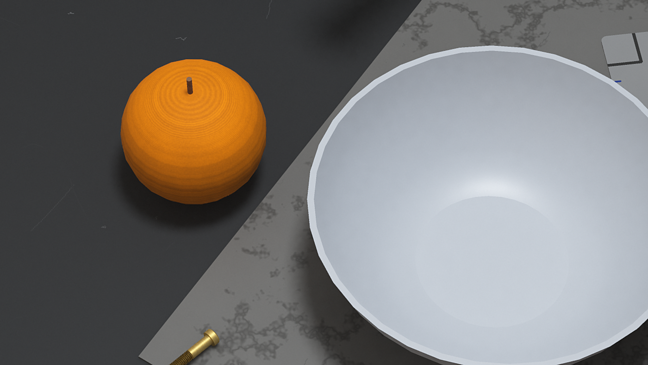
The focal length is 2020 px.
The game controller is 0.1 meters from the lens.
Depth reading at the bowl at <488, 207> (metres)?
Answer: 0.96 meters.
